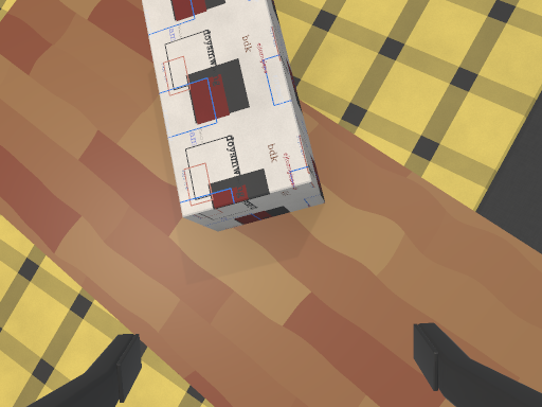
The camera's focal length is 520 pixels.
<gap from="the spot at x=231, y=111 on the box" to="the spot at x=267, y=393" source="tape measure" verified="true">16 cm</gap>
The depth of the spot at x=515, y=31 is 30 cm.
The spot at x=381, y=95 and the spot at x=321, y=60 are 4 cm apart.
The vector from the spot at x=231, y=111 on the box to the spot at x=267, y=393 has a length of 16 cm.
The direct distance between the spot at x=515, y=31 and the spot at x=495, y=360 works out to 19 cm.
